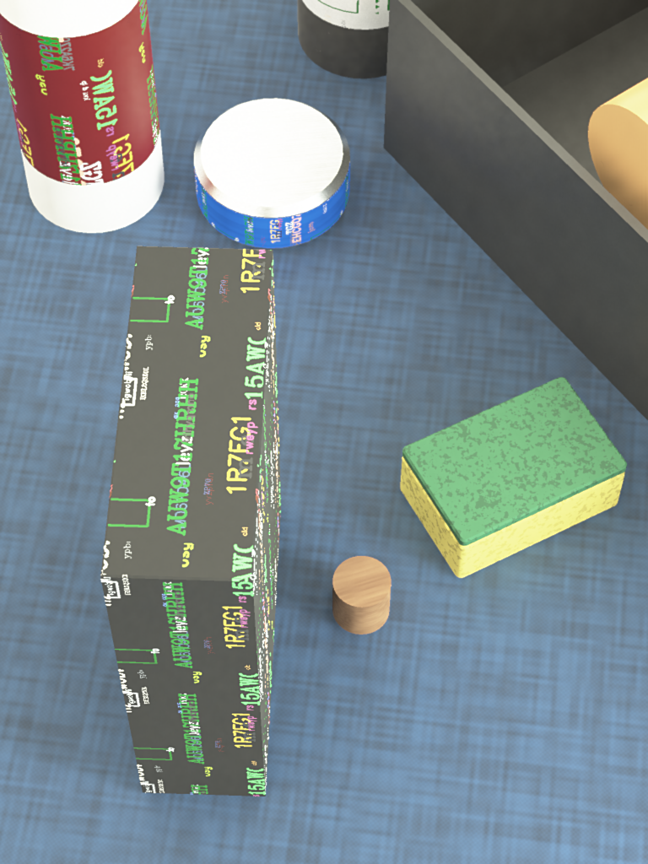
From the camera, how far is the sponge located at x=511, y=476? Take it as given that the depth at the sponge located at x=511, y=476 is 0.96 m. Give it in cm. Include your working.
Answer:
Distance = 96.0 cm (your figure)
Answer: 96.0 cm
